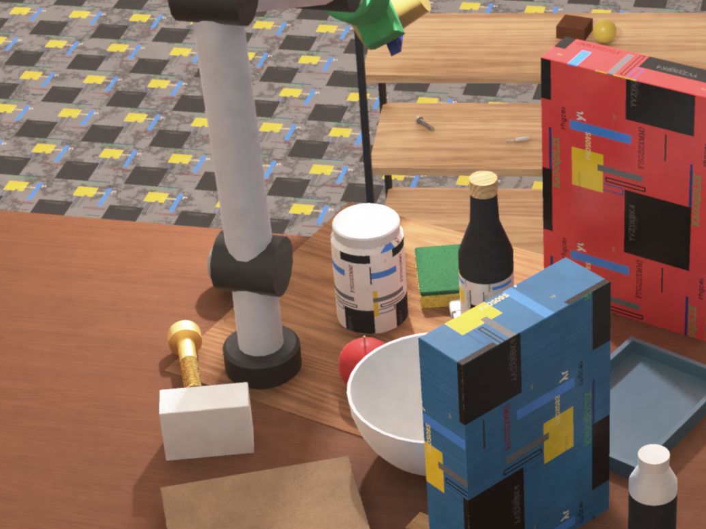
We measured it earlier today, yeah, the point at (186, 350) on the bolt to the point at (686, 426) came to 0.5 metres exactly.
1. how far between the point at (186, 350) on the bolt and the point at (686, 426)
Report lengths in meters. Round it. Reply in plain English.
It's 0.5 metres, as stated.
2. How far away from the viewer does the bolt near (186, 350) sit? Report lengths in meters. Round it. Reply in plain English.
That's 2 metres.
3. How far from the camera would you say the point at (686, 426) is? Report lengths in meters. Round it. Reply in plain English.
Depth: 1.9 metres.
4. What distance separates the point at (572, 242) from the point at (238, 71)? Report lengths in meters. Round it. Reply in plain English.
I get 0.4 metres.
